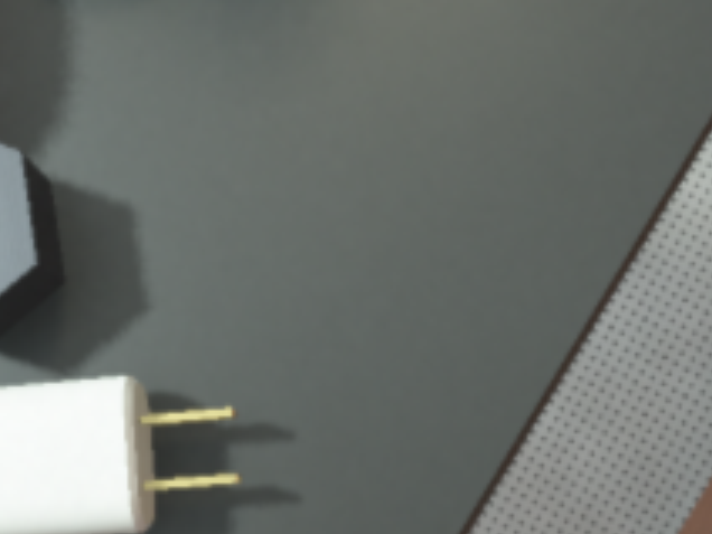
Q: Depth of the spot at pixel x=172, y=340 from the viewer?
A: 8.3 inches
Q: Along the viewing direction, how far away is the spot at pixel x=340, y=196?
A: 8.6 inches
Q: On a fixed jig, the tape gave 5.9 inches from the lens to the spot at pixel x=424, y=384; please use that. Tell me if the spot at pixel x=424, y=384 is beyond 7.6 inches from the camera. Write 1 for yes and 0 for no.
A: 0
